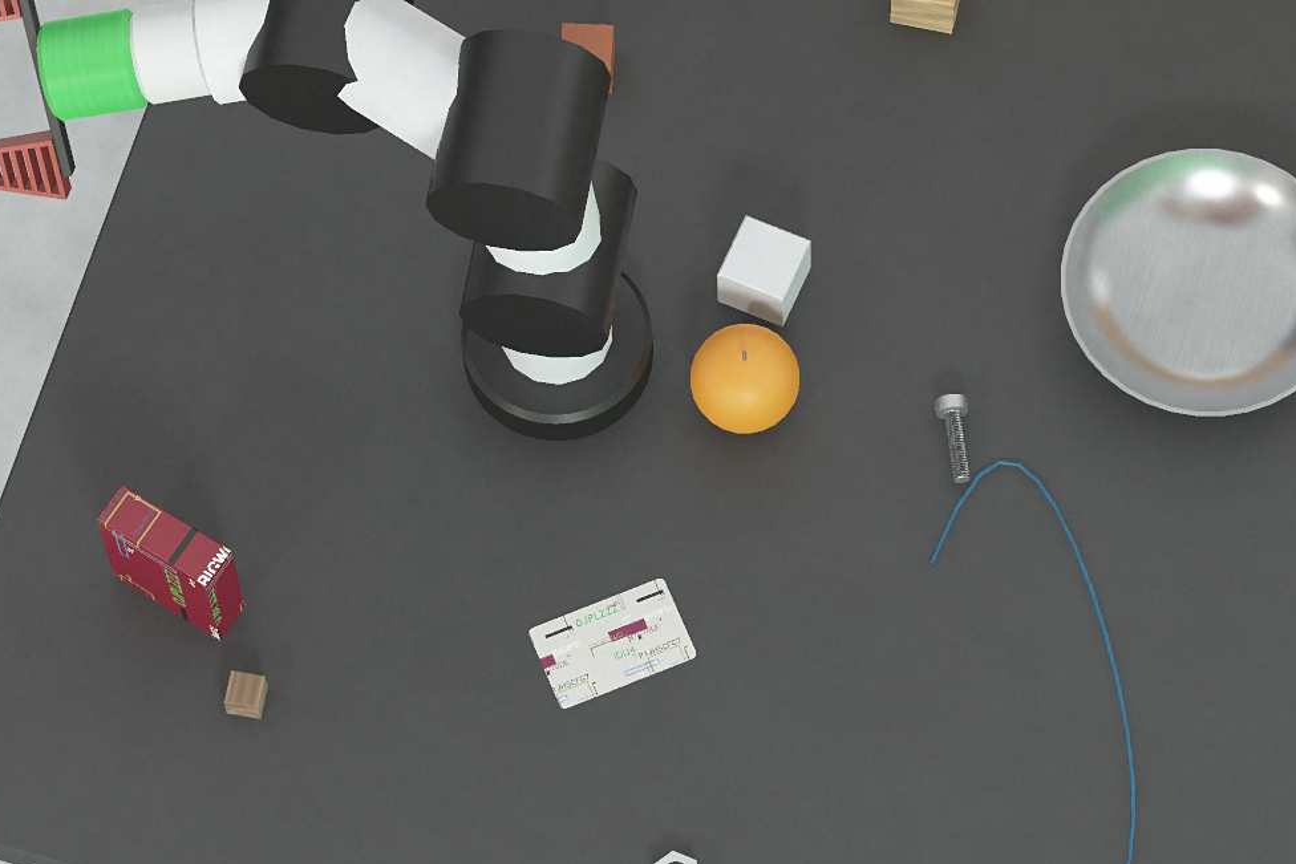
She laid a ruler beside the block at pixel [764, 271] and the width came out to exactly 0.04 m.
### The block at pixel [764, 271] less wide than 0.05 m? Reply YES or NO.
YES.

